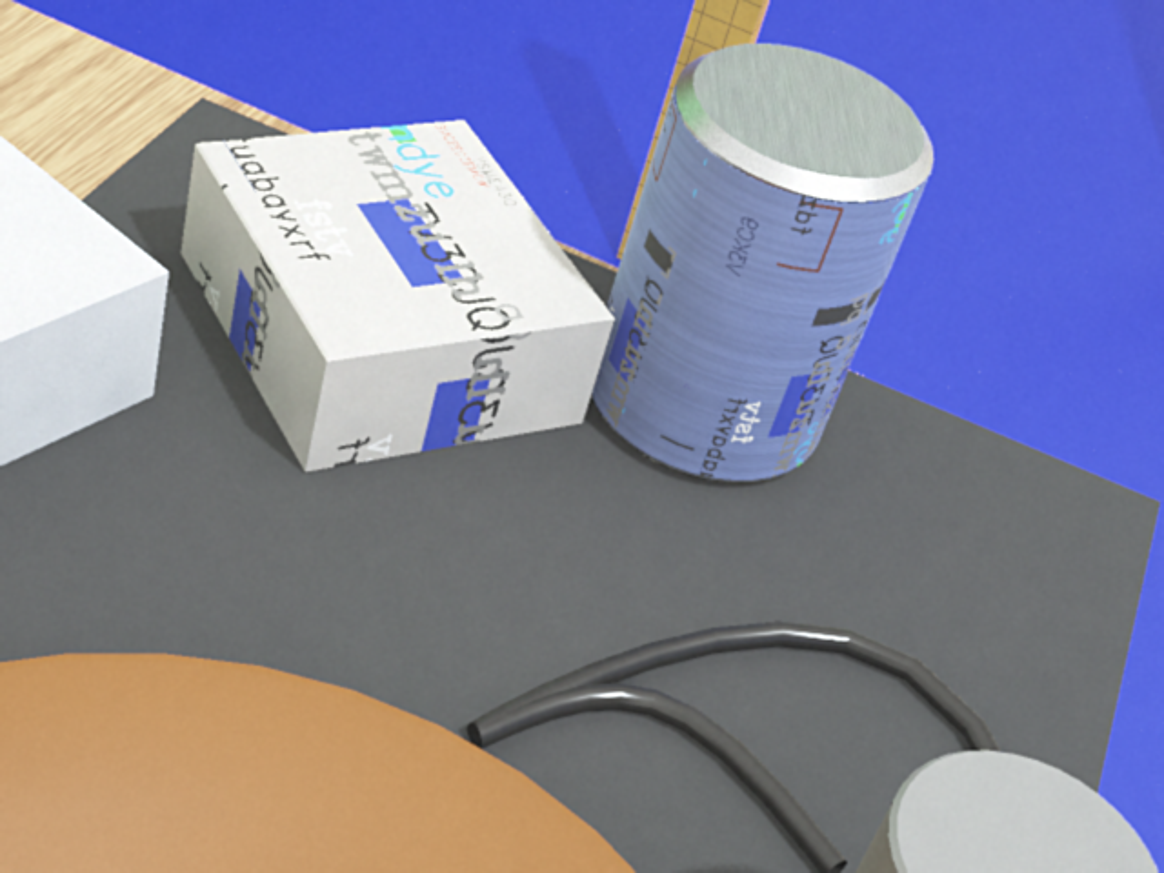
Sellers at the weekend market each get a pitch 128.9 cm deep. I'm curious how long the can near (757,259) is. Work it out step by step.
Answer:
Distance ≈ 57.5 cm
Edges: (687, 473), (826, 57)
Apparent size = √((826 - 687)² + (473 - 57)²) = 439 px
Focal length ≈ 2000 px
Physical size = distance · apparent size / focal length = 57.5 · 439 / 2000 = 12.6 cm
